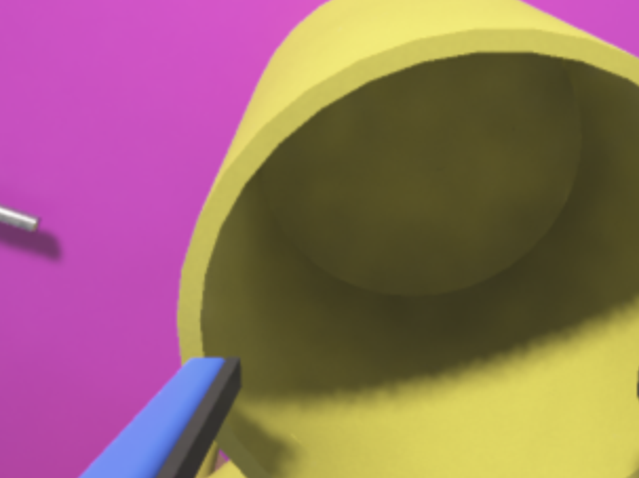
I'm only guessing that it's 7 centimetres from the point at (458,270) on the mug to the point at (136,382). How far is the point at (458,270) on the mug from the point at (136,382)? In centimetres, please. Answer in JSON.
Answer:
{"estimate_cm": 9.2}
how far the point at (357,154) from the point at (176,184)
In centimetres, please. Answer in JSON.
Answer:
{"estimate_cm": 4.5}
